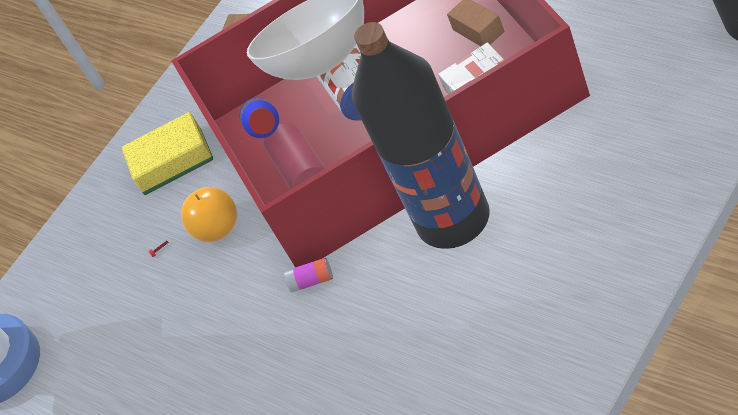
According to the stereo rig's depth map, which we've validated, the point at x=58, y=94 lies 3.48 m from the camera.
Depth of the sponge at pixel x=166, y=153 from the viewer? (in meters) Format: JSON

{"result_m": 1.8}

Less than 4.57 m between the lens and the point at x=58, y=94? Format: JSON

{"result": true}

